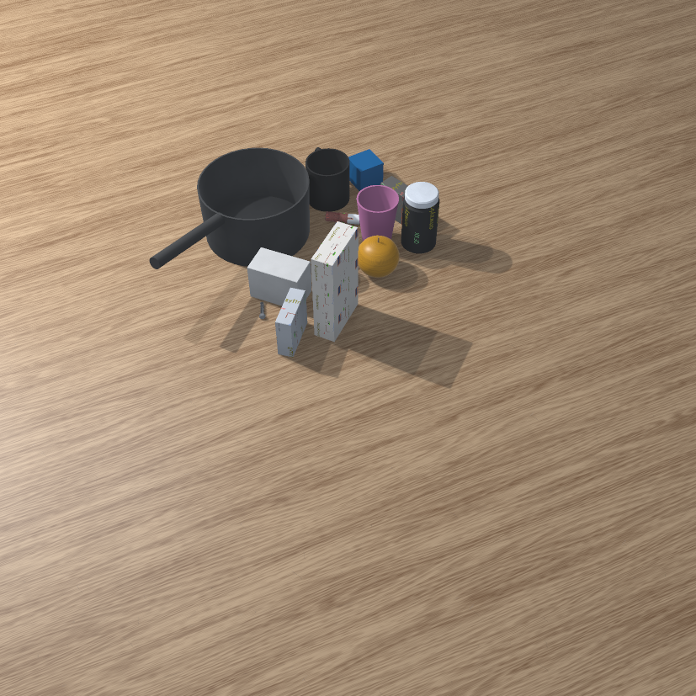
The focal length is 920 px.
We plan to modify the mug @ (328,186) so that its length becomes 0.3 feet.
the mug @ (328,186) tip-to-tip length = 0.4 feet
